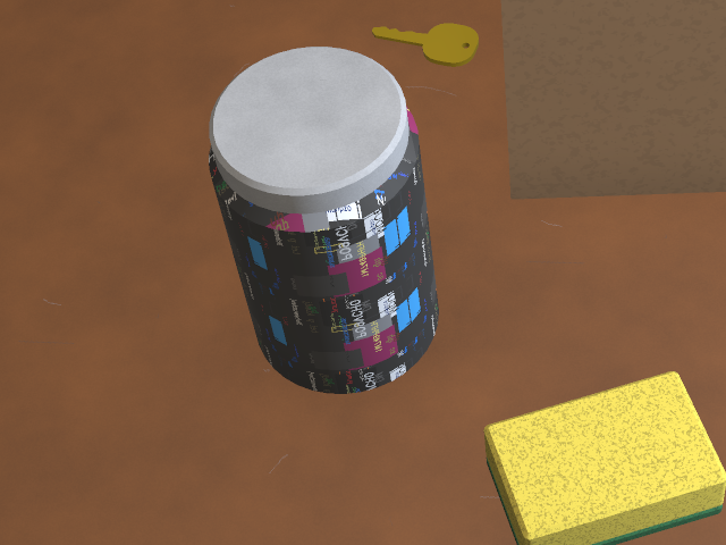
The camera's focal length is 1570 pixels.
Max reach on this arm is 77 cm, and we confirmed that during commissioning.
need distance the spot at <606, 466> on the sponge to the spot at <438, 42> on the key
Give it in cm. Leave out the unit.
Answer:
28.3
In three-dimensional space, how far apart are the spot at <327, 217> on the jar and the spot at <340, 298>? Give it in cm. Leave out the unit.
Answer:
4.9
